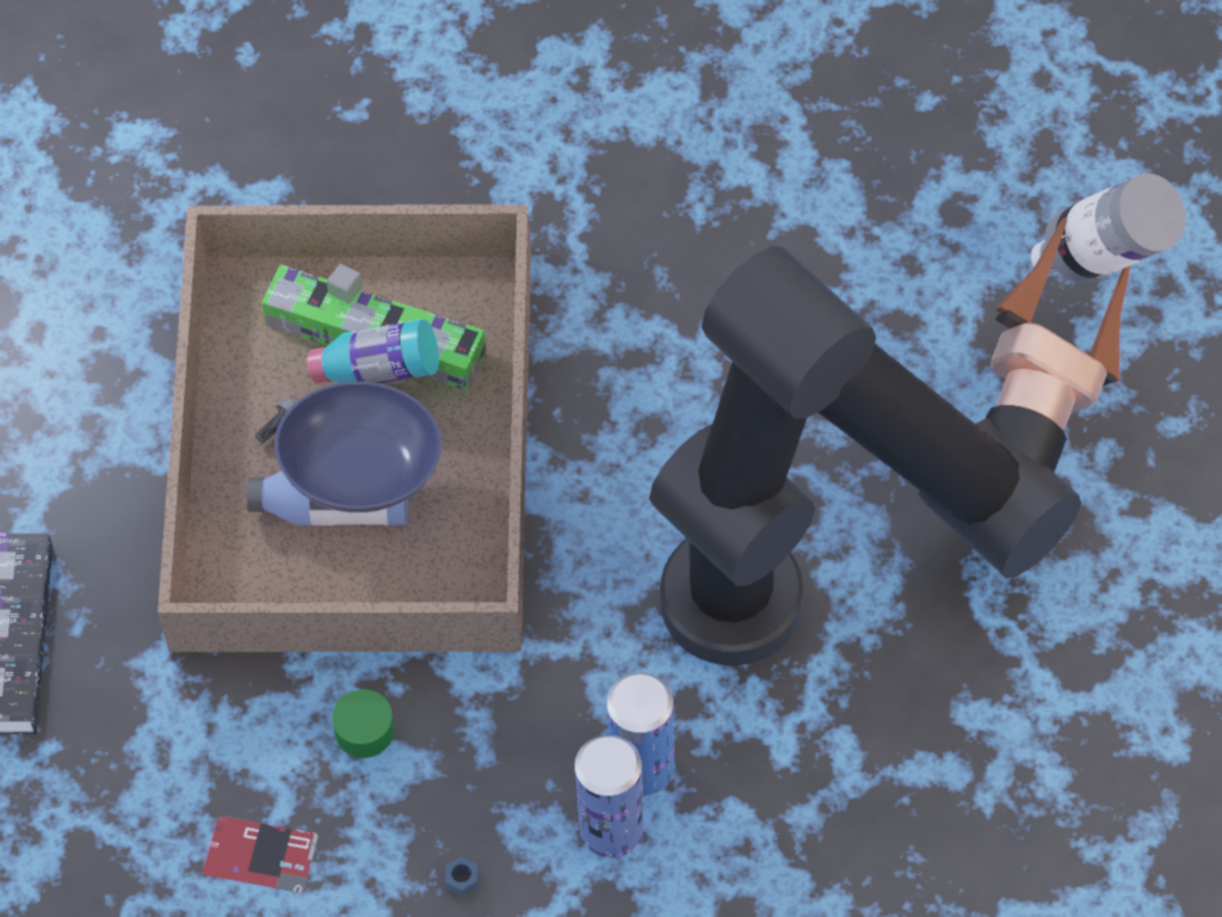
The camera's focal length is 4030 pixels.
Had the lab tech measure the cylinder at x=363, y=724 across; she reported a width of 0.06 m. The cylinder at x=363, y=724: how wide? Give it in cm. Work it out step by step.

True size ≈ 6.0 cm (from the question)
Answer: 6.0 cm
